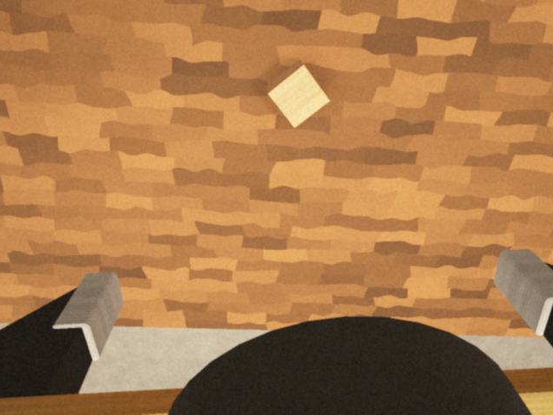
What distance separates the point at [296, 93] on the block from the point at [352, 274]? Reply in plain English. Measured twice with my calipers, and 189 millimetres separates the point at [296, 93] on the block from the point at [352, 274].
189 millimetres
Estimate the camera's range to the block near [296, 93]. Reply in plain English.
291 millimetres from the camera.
